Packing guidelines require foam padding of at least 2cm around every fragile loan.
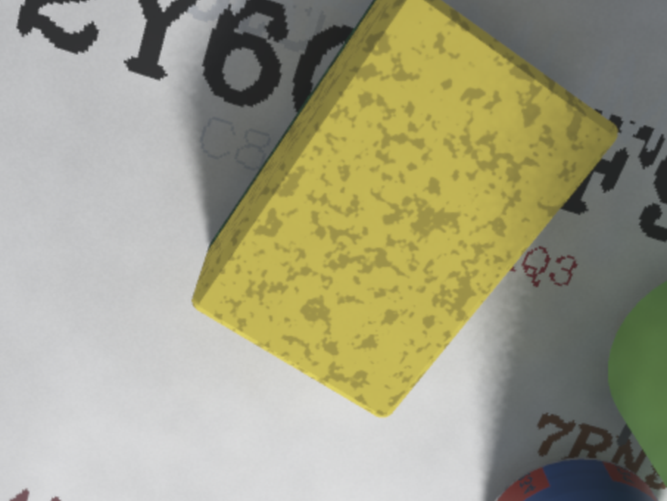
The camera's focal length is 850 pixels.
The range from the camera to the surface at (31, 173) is 21.9cm.
